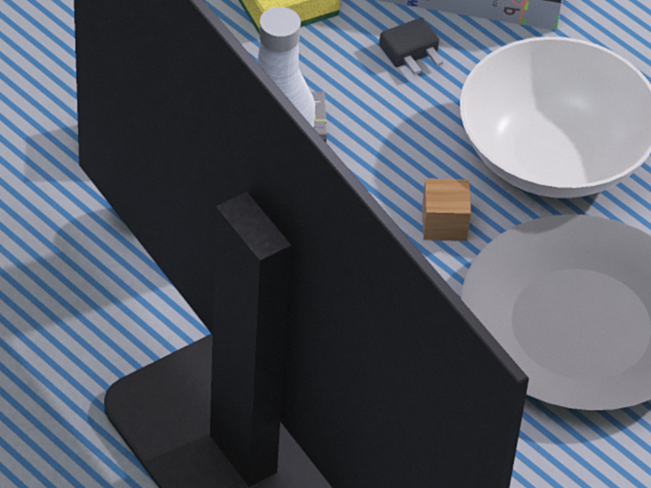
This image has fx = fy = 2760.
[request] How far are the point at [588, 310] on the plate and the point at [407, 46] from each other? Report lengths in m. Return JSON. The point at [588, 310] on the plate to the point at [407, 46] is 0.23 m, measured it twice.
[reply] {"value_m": 0.23}
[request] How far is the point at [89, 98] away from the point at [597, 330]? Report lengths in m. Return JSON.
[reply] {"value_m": 0.34}
